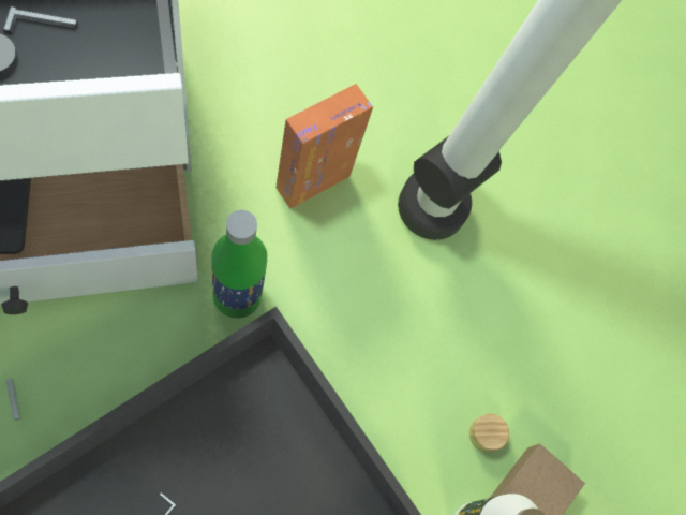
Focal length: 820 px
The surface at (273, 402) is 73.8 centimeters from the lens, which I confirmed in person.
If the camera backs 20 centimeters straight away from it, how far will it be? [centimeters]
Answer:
93.8 centimeters.
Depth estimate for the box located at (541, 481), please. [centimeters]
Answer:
71.6 centimeters.
